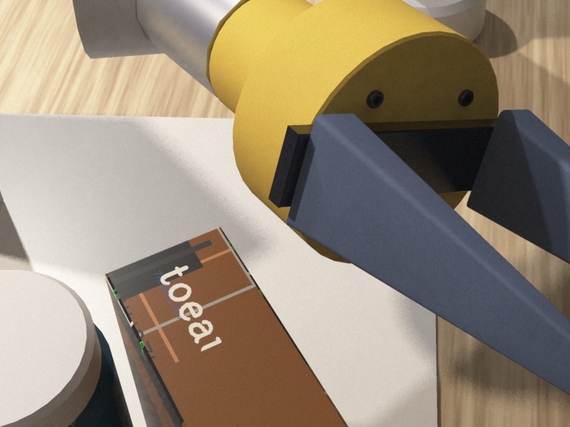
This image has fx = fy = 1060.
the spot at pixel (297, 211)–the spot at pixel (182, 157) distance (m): 0.295
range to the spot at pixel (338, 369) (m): 0.467
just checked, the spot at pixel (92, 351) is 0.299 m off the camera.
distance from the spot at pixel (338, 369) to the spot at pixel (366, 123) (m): 0.208
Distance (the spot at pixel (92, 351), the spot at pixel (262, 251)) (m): 0.221
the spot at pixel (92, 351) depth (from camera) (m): 0.299
